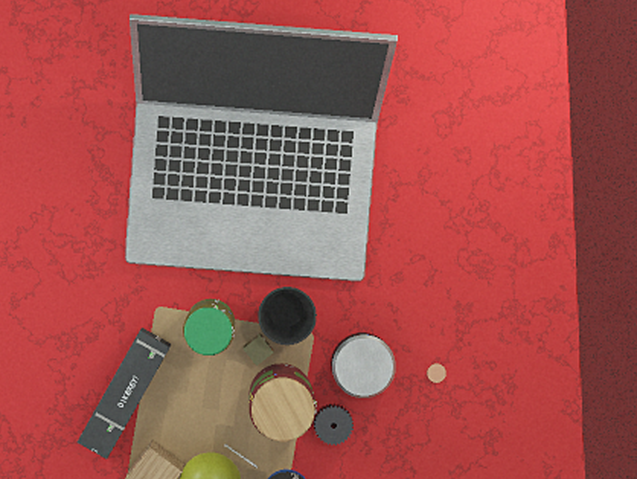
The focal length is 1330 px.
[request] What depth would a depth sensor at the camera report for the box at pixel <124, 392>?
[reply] 177 cm
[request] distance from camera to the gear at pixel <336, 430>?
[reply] 180 cm
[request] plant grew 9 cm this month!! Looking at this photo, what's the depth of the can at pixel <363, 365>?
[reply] 178 cm
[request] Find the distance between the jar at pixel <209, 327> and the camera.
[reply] 170 cm
